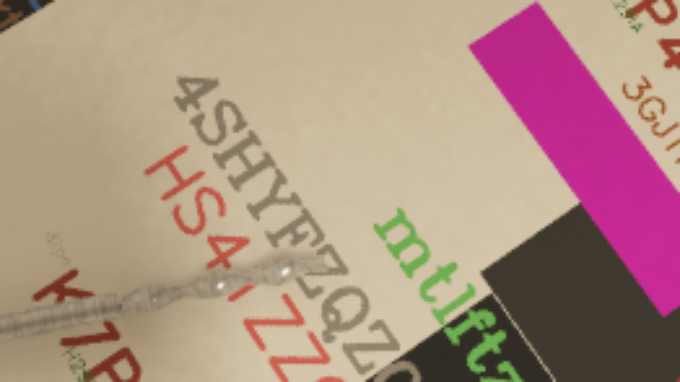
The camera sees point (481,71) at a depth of 21.1 centimeters.
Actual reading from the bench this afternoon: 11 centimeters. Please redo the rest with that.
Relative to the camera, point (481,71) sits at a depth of 11 centimeters.
